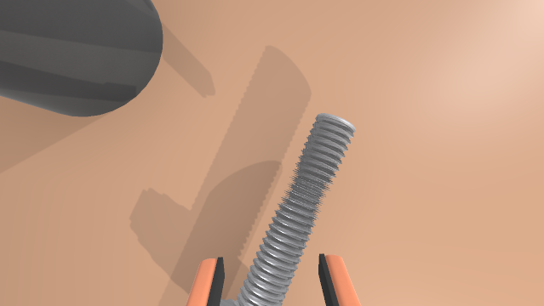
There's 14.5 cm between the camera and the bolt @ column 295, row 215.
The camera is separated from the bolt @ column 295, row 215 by 14.5 cm.
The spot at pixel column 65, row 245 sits 18.2 cm from the camera.
